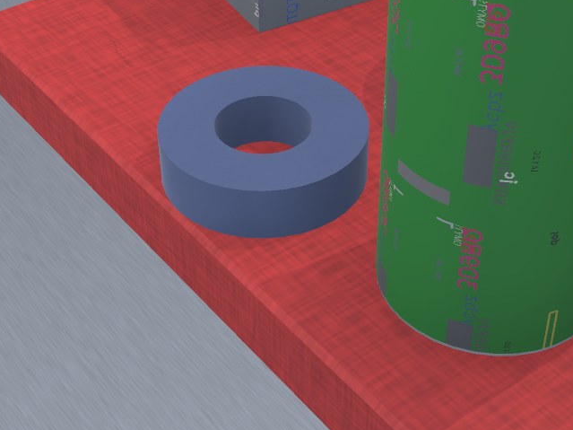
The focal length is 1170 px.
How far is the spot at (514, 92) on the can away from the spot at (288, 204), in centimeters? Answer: 10.8 centimetres
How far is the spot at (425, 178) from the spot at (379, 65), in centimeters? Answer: 15.2 centimetres
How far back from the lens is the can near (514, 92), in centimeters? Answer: 26.5 centimetres
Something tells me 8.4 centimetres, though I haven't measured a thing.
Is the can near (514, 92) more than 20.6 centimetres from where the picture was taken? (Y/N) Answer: Y
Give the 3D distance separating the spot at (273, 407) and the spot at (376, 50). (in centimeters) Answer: 98.9 centimetres
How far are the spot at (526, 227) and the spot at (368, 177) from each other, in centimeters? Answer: 10.3 centimetres
